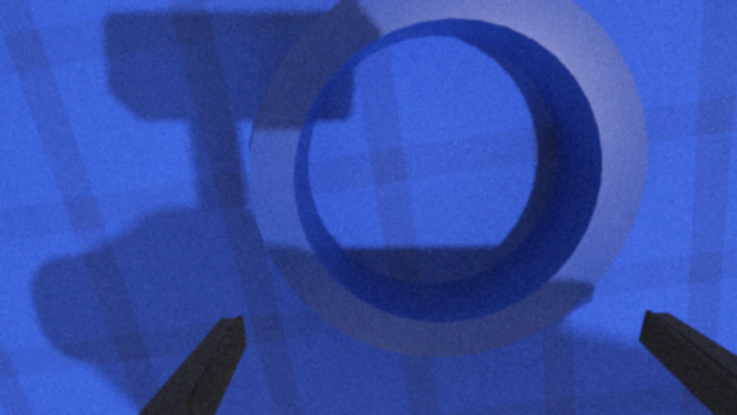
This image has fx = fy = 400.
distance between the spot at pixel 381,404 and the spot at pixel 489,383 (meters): 0.04
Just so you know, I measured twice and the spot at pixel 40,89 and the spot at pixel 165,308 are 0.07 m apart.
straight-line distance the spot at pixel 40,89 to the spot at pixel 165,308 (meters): 0.07
